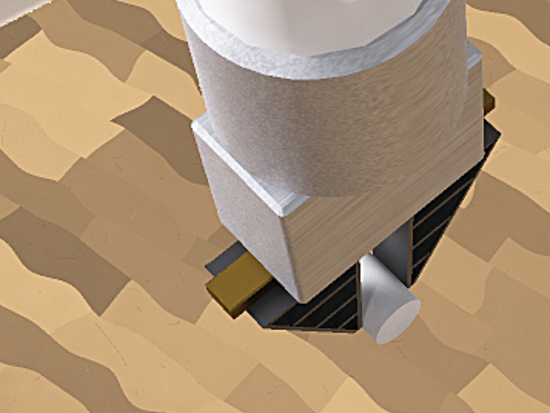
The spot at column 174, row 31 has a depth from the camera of 205 cm.
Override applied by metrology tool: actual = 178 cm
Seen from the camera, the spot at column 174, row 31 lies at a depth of 178 cm.
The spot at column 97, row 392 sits 154 cm from the camera.
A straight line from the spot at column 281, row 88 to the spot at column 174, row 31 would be 146 cm long.
